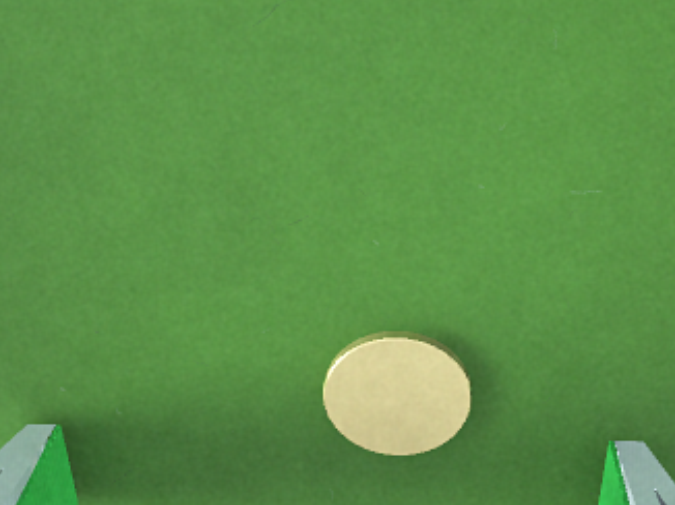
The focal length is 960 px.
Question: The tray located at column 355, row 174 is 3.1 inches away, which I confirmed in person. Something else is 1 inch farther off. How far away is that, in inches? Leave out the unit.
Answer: 4.1

